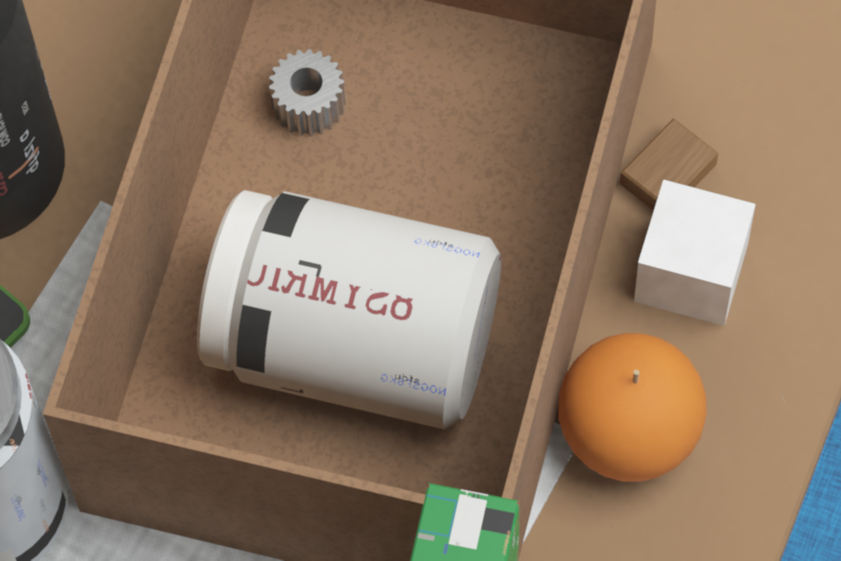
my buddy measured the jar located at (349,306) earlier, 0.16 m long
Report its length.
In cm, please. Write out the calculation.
Real span = 16.0 cm (as stated)
No estimate is needed, so the answer is 16.0 cm.
